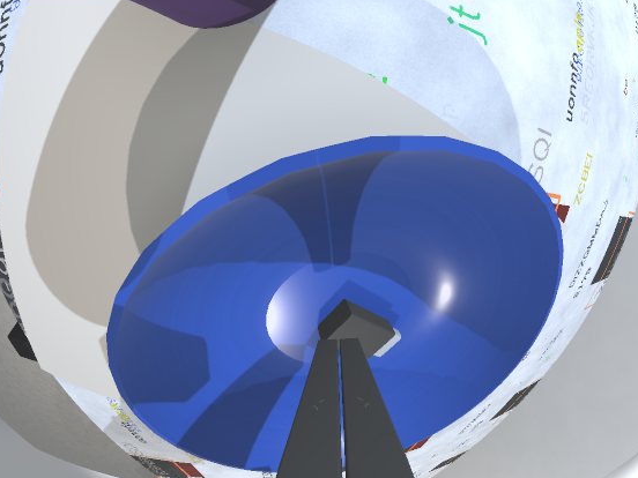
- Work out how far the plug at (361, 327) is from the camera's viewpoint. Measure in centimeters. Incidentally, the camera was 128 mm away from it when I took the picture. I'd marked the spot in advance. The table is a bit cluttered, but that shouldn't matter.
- 12.8 cm.
